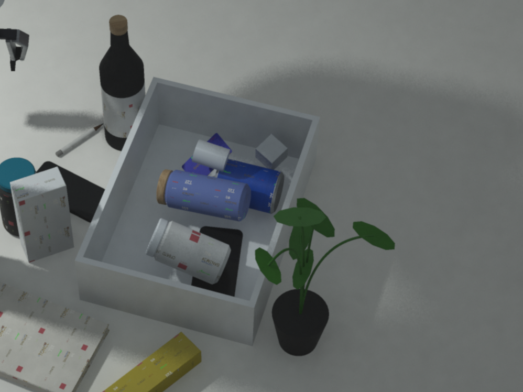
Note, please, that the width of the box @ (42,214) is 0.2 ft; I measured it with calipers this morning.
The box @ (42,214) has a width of 0.2 ft.
